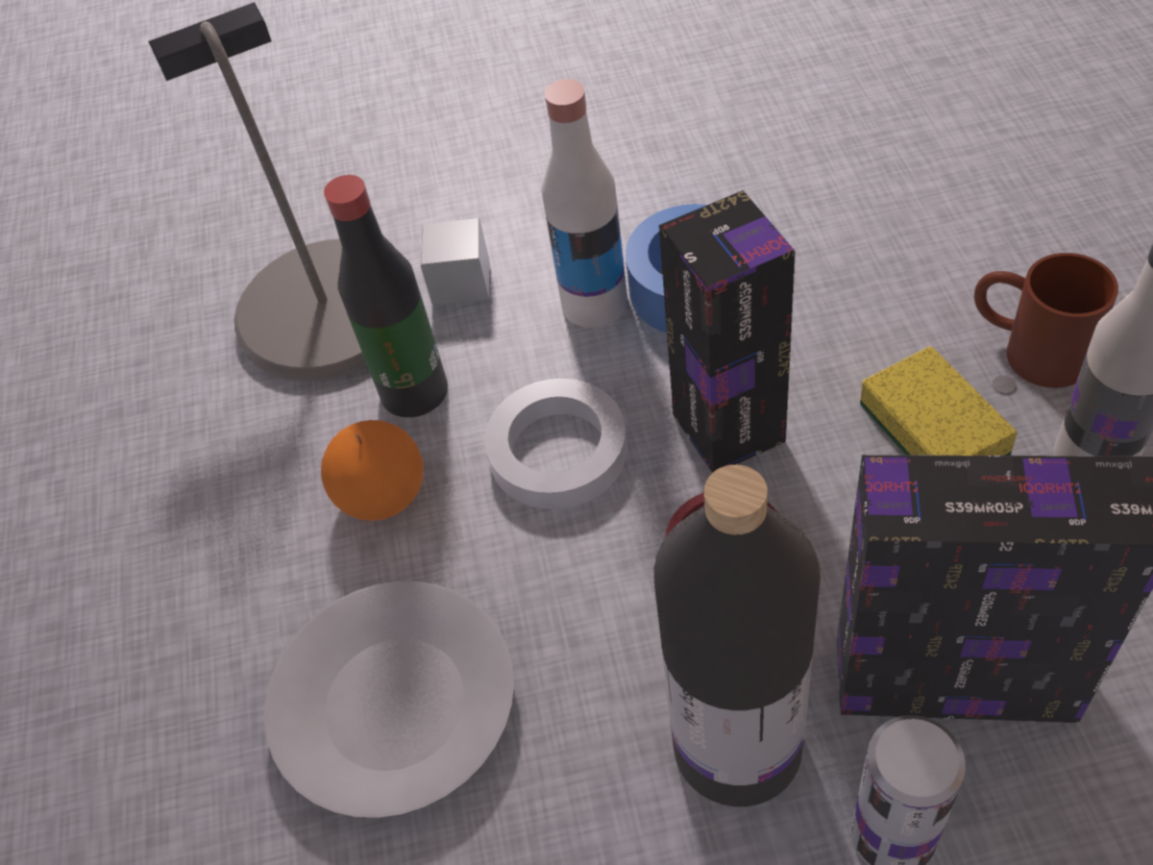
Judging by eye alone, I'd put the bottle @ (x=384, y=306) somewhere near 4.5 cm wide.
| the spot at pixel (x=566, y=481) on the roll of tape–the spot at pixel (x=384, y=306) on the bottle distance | 19.4 cm. |
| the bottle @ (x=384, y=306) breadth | 5.8 cm. |
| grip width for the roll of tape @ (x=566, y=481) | 11.1 cm. |
